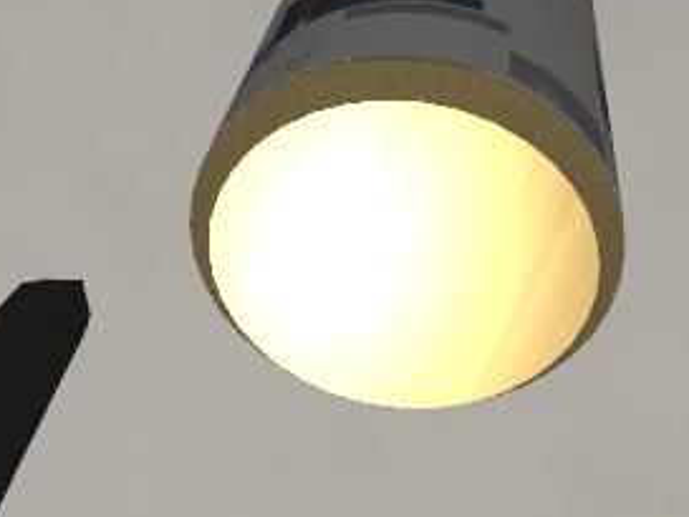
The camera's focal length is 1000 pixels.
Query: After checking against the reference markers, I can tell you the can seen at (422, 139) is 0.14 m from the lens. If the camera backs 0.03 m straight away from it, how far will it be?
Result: 0.17 m
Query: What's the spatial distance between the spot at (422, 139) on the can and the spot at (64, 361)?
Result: About 0.055 m
